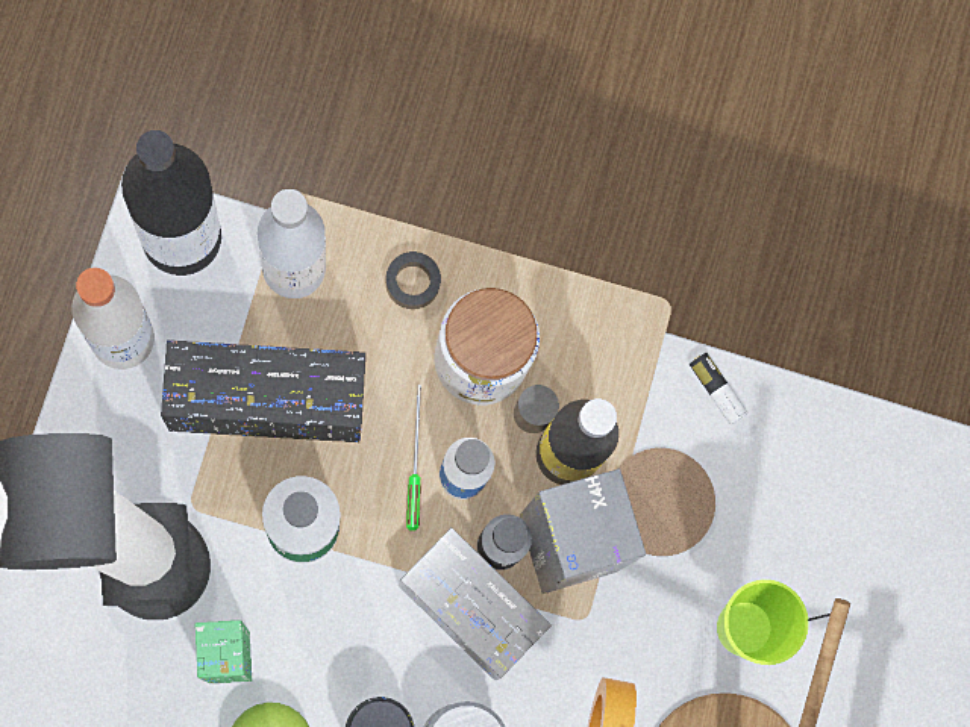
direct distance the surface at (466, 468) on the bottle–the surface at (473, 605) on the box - 13 centimetres
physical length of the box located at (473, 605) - 12 centimetres
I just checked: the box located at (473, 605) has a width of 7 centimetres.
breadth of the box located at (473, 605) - 7 centimetres
